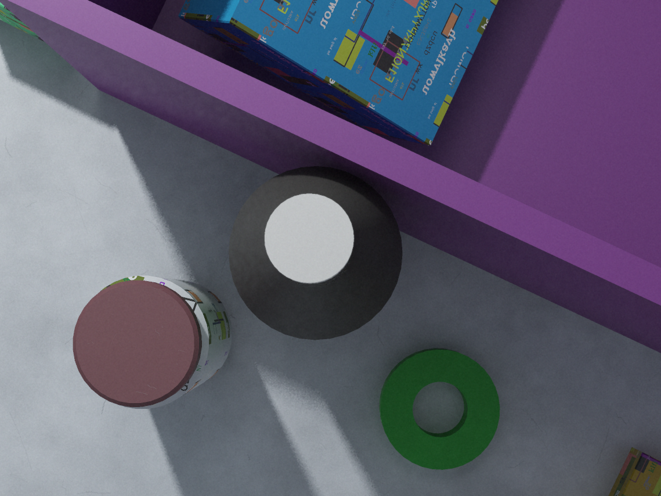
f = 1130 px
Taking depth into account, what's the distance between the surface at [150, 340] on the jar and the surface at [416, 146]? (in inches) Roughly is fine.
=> 9 in.
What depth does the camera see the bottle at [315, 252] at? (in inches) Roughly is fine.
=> 15 in.
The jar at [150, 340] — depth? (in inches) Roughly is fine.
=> 21 in.
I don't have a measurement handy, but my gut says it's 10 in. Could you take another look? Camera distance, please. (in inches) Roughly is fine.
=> 21 in.
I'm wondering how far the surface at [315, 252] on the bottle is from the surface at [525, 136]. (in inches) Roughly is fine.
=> 13 in.
